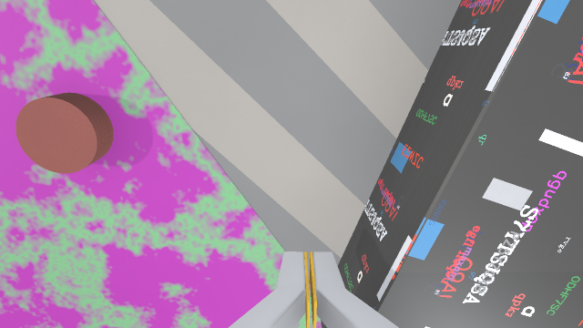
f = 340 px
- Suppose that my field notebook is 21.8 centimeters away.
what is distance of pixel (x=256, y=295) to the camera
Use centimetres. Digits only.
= 17.1
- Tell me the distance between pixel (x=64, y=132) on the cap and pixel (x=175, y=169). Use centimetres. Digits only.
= 4.3
